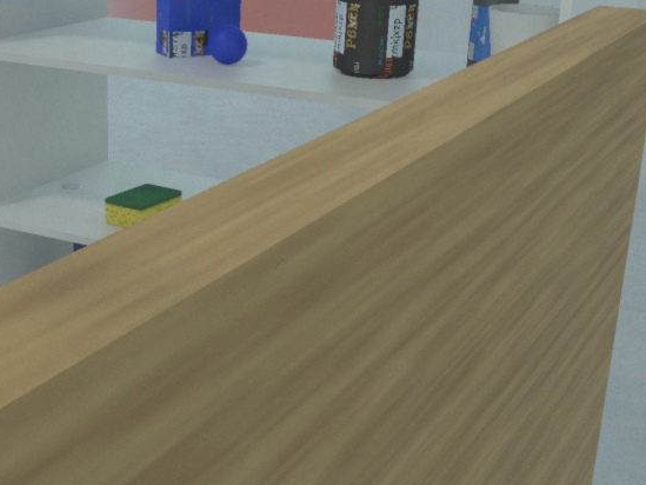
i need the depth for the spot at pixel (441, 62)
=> Looks like 1.419 m.
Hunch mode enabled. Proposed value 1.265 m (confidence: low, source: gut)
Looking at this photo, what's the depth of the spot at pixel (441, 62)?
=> The spot at pixel (441, 62) sits about 1.419 m away.
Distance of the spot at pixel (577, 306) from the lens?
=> Roughly 0.357 m from the viewpoint.
